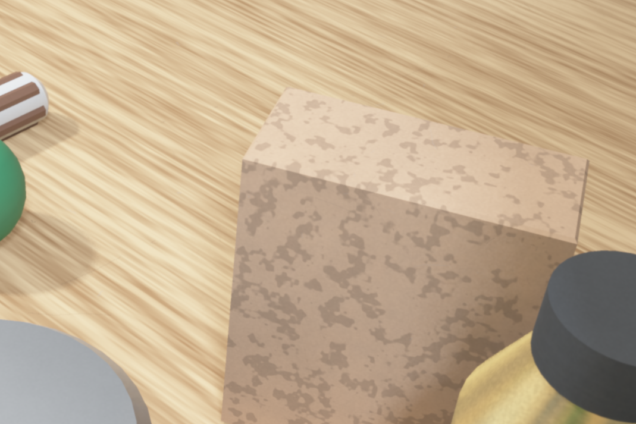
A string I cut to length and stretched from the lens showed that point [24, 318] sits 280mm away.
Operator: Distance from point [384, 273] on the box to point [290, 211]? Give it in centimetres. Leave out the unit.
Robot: 2.3
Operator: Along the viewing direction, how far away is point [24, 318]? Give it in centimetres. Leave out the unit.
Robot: 28
